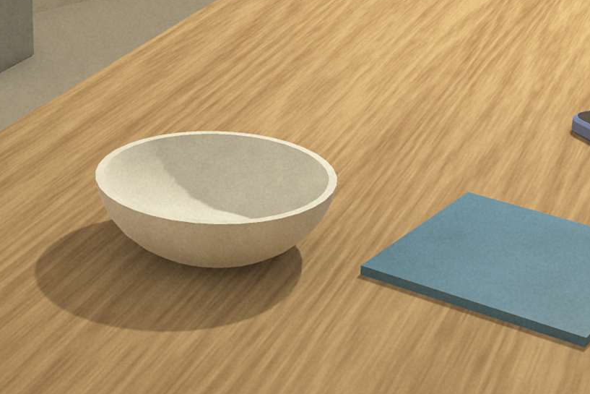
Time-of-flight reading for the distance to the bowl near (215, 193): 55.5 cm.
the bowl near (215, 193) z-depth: 55.5 cm
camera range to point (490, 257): 52.1 cm
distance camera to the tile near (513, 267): 51.5 cm
